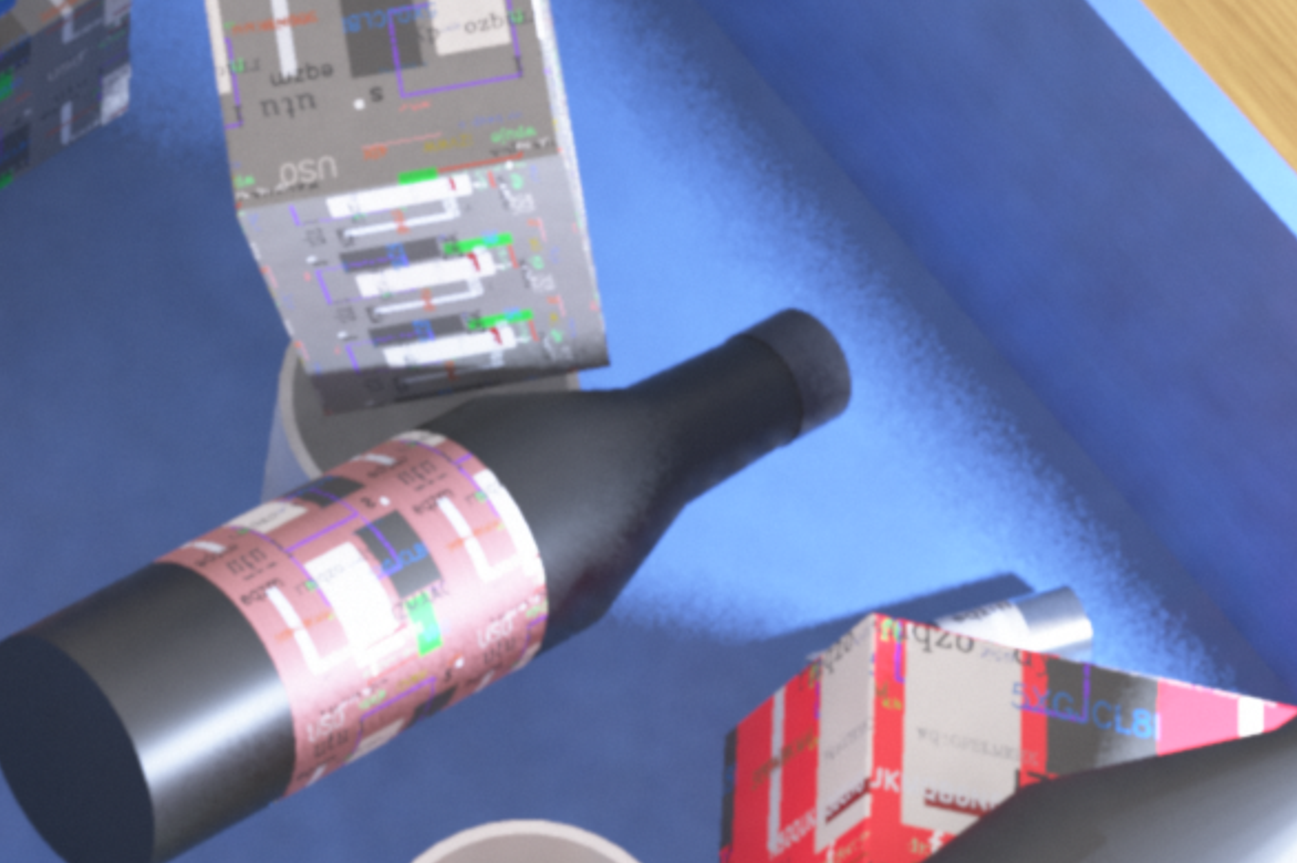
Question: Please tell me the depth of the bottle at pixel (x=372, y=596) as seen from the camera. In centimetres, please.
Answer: 112.7 centimeters

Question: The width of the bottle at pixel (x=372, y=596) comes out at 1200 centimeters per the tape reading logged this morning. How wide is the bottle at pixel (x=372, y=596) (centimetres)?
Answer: 1200 centimeters can't be right. It looks like about 5.9 centimeters.

